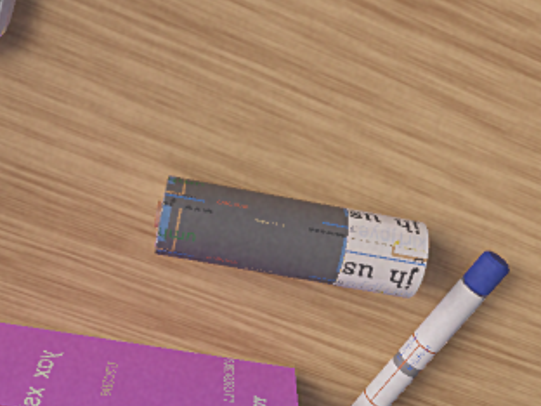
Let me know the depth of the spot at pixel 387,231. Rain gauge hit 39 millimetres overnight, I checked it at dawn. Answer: ~210 millimetres
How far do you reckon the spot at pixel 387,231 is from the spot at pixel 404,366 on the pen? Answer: ~50 millimetres
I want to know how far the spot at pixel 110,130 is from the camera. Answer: ~212 millimetres
